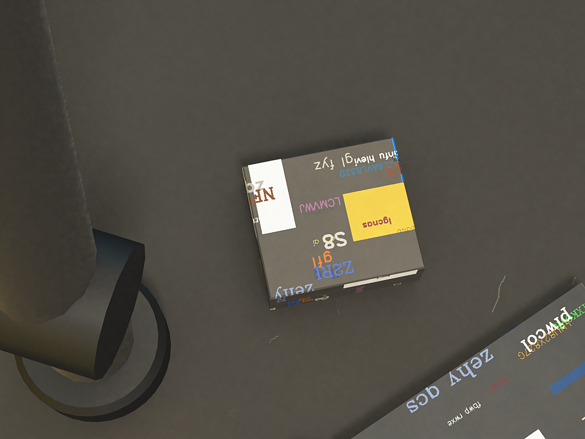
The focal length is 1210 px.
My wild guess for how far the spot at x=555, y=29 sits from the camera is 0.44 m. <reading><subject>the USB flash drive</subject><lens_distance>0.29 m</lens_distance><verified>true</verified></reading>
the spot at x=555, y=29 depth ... 0.71 m
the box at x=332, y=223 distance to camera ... 0.64 m
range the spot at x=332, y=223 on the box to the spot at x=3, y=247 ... 0.26 m
